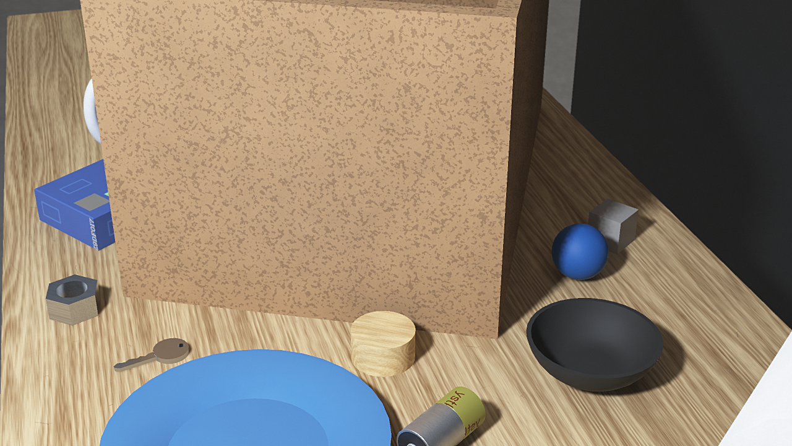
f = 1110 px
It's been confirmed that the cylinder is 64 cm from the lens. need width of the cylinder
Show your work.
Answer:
Distance from the camera ≈ 64.0 cm (your figure)
Endpoints: (351, 343), (414, 343)
Span in the image = 414 - 351 = 63 px
Physical span = distance from the camera × span in the image / focal length = 64.0 × 63 / 1110 = 3.6 cm
